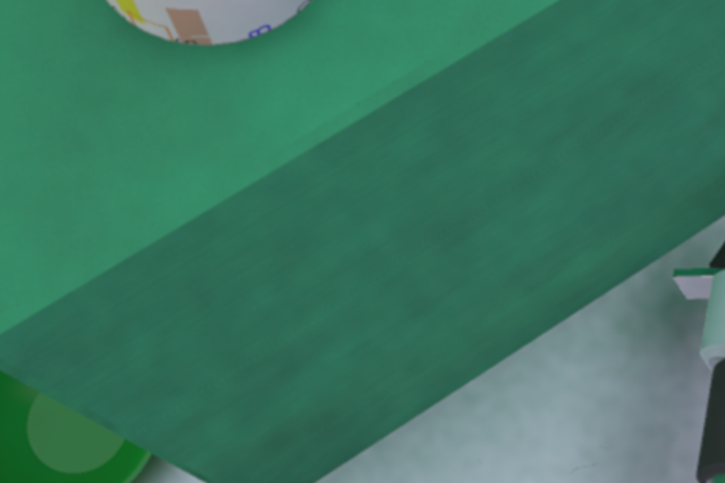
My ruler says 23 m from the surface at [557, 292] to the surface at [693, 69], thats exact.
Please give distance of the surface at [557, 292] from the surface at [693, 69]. I think there's been a mix-up: it looks like 23.2 centimeters, not 23 m.
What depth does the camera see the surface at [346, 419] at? 60.6 centimeters
